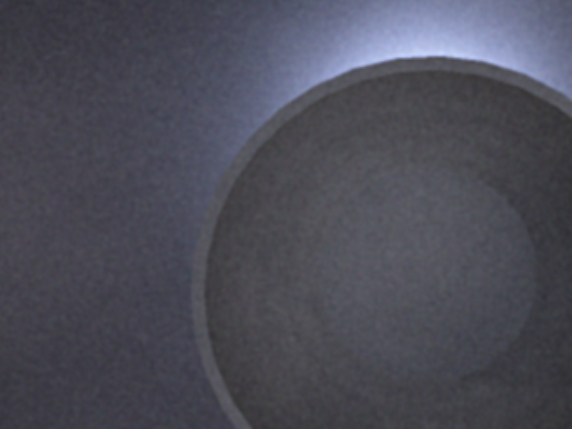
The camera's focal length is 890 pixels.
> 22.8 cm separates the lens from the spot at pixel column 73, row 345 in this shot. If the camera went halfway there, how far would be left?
11.4 cm
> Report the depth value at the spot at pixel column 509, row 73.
17.1 cm
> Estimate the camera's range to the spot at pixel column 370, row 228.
21 cm
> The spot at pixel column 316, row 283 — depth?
21.2 cm
